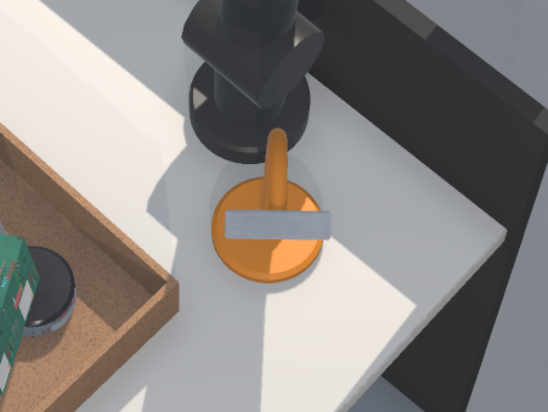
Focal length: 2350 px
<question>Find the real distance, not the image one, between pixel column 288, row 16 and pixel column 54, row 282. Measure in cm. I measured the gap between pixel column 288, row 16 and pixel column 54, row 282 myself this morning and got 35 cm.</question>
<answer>35 cm</answer>
